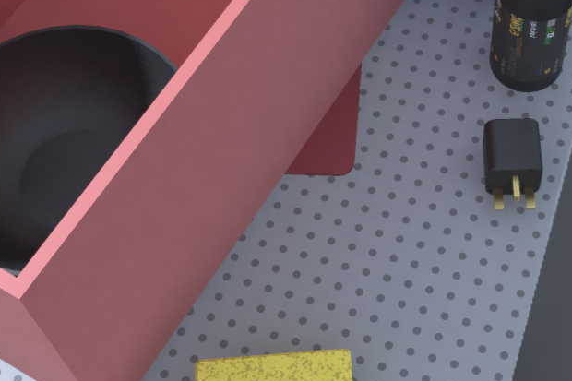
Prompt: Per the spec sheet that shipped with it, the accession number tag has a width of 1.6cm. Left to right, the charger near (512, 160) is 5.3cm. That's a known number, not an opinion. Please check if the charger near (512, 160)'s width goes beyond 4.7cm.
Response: yes

